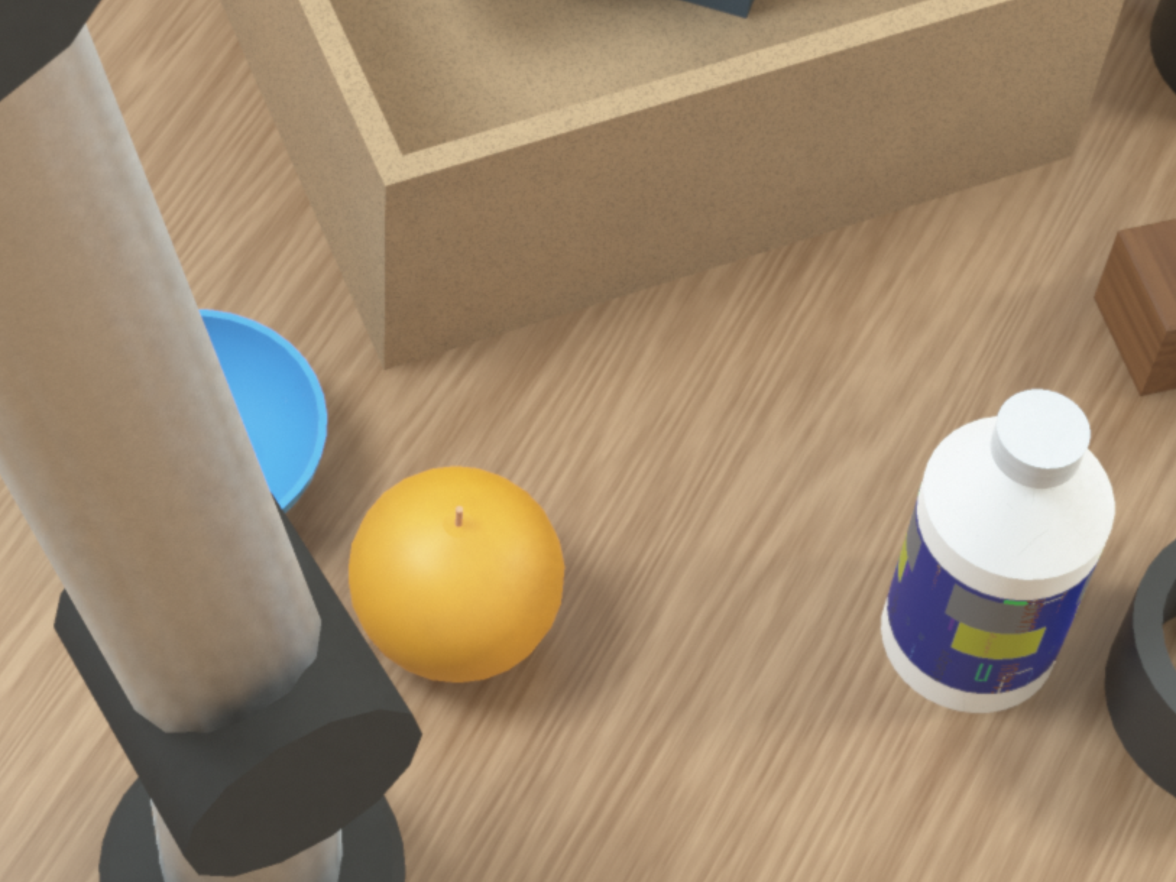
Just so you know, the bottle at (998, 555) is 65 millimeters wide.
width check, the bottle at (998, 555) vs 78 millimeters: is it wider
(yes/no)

no

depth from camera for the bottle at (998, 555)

around 1003 millimeters

